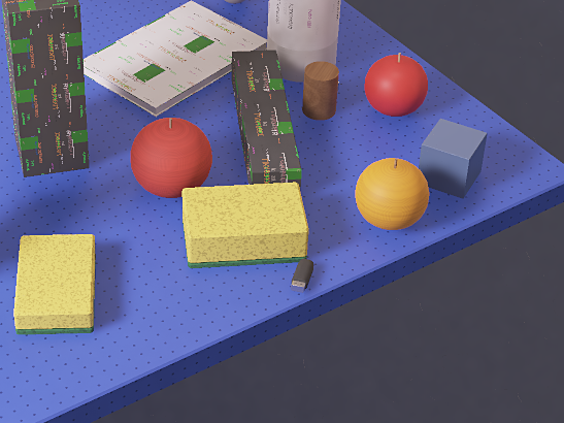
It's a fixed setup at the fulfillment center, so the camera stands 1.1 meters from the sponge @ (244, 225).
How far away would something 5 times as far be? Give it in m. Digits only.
5.5
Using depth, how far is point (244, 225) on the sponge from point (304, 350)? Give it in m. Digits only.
0.7
